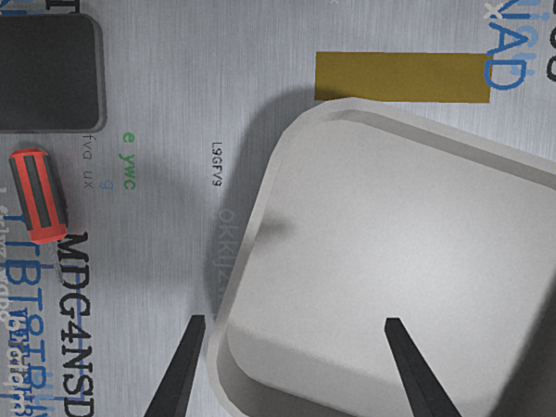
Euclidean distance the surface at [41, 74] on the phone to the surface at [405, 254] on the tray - 27 centimeters
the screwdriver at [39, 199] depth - 20.2 centimeters
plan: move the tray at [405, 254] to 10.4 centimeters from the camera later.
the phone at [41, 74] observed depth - 20.5 centimeters
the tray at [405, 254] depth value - 21.7 centimeters
